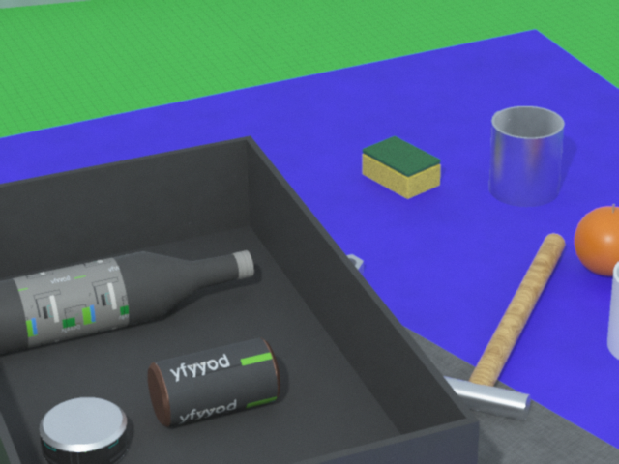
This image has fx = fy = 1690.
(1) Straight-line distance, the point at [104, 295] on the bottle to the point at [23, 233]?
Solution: 0.18 m
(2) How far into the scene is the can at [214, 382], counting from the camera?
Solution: 1.67 m
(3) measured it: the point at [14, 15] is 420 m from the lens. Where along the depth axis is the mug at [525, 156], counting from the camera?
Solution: 2.03 m
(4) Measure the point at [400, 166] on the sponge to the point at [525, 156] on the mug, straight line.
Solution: 0.16 m
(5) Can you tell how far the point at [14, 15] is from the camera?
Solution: About 4.59 m, going by the photo. Is 420 m a typo?
